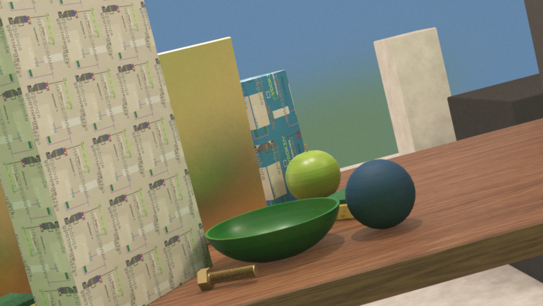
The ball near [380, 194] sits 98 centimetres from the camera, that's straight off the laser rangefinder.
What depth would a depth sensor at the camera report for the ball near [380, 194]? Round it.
From what you told me, 98 centimetres.
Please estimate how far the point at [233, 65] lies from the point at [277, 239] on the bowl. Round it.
32 centimetres
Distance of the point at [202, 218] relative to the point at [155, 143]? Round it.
21 centimetres
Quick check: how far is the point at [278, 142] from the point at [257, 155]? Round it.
I get 5 centimetres.
